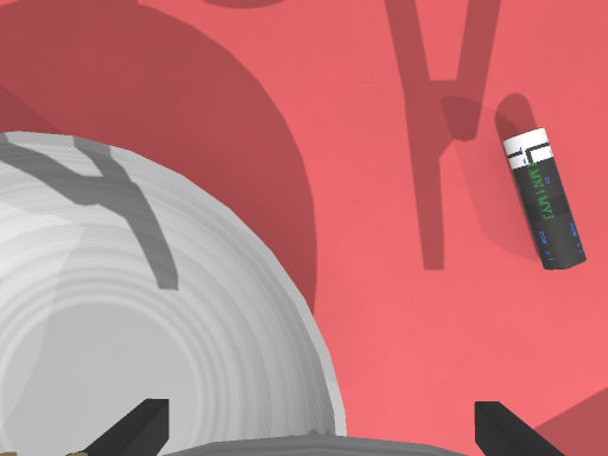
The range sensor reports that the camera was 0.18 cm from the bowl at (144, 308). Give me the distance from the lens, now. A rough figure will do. 0.18 cm can't be right. It looks like about 0.18 metres.
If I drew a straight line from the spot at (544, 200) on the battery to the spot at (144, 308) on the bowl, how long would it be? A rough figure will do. 0.15 metres
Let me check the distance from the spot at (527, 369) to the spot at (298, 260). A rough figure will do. 0.1 metres
